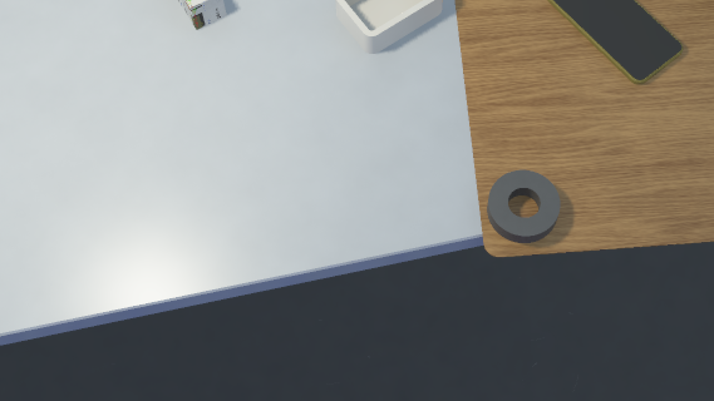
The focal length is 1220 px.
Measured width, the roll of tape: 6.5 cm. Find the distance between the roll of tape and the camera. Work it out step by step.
Real span = 6.5 cm, as given
Opposite edges: (487, 206), (560, 206)
Span in pixels = 560 - 487 = 73 px
Depth = focal length · real span / span in pixels = 1220 · 6.5 / 73 = 108.6 cm
